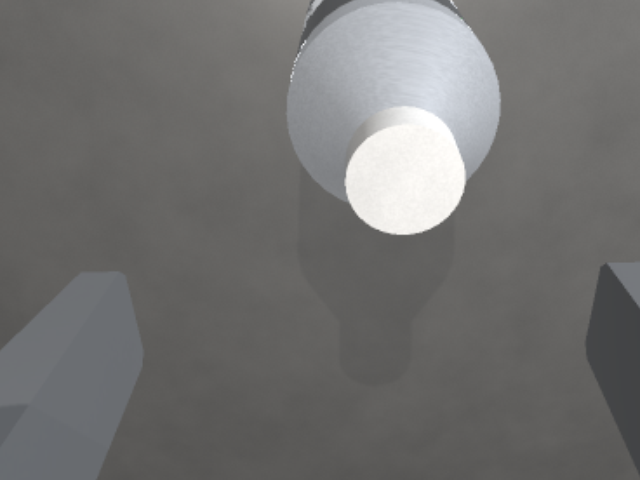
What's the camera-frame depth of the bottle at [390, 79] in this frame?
17.6 cm
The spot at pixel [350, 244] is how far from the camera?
35.7 cm
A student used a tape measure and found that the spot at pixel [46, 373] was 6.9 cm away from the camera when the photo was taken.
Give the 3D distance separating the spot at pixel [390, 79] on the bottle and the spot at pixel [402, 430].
30.7 cm
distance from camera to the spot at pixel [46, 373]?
6.9 cm
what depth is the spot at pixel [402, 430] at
42.9 cm
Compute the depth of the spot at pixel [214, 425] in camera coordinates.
43.2 cm
